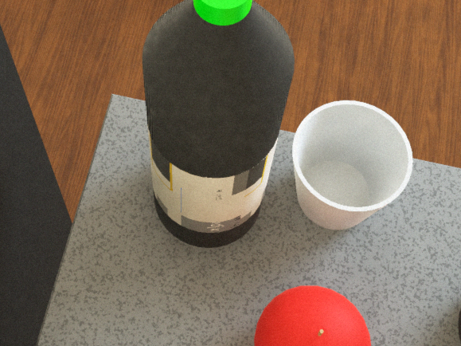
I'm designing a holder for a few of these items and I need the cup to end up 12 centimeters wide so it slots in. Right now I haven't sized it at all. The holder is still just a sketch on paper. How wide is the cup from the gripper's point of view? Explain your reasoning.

Distance from the camera ≈ 64.6 cm
Endpoints: (297, 192), (398, 125)
Apparent size = √((398 - 297)² + (192 - 125)²) = 121 px
Focal length ≈ 870 px
True size = distance from the camera × apparent size / focal length = 64.6 × 121 / 870 = 9.0 cm
